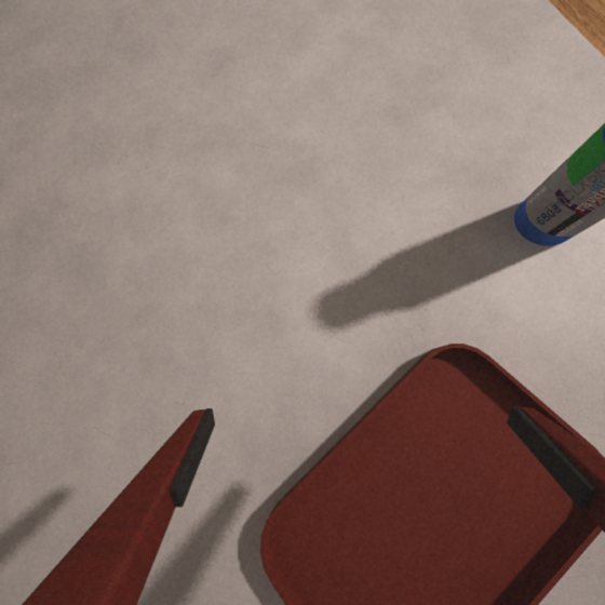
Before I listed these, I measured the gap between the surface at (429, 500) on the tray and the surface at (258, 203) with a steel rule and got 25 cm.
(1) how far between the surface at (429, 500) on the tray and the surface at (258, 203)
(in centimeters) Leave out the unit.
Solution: 25
